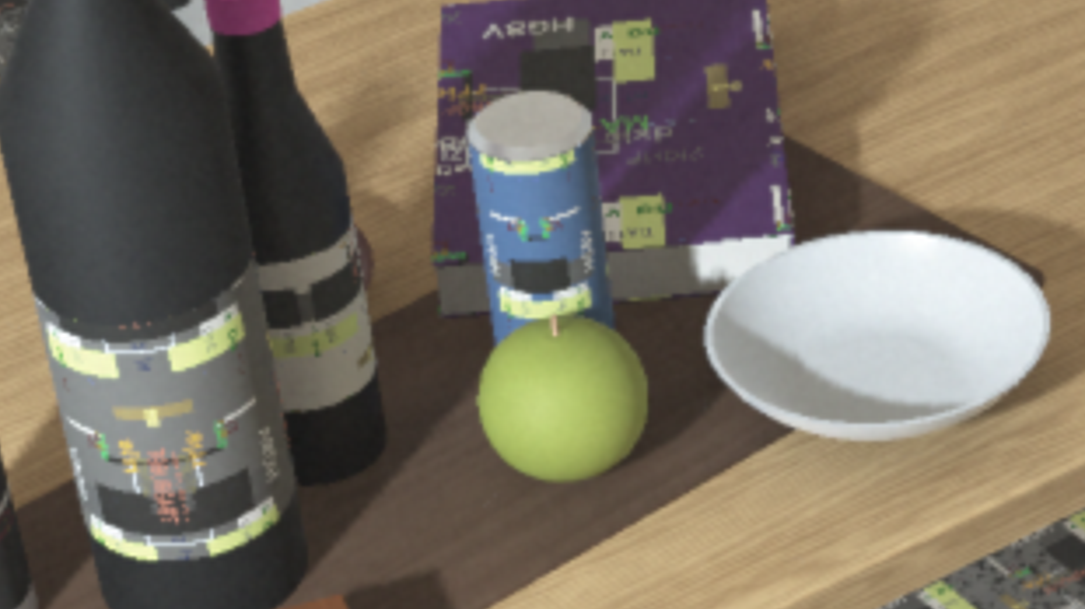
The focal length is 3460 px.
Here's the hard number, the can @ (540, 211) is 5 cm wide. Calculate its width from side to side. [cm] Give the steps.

Real span = 5.0 cm (your figure)
Answer: 5.0 cm
